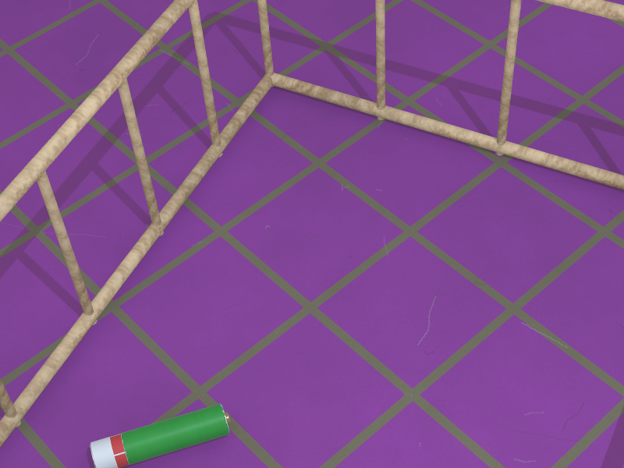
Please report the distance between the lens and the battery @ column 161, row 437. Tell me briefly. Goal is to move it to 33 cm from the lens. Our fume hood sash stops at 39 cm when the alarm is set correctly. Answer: That's 35.2 cm.
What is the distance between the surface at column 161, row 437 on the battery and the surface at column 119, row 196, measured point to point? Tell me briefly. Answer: My estimate is 11.9 cm.
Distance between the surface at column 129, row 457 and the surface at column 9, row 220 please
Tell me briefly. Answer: About 12.6 cm, straight-line.
